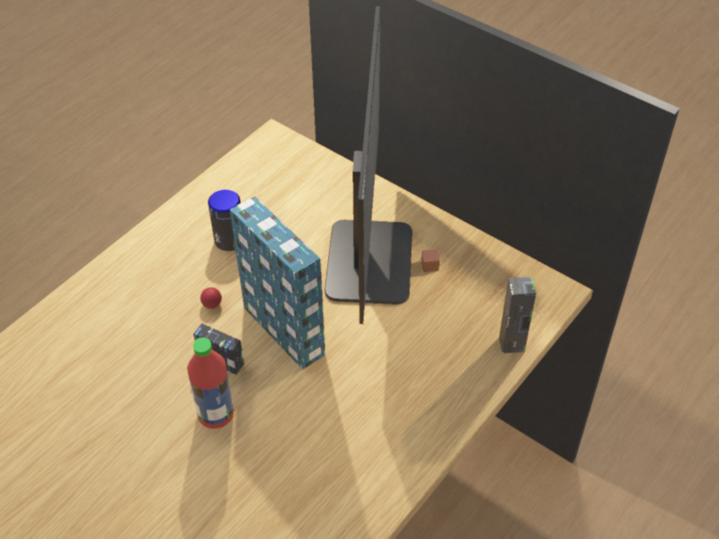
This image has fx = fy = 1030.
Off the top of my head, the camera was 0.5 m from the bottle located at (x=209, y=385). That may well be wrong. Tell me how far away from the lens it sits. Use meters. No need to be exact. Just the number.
1.8
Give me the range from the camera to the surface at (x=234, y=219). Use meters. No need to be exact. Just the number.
1.8
